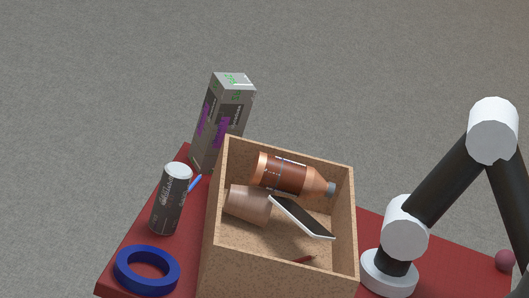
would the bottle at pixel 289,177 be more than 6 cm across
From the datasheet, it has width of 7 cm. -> Yes
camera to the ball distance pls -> ~280 cm
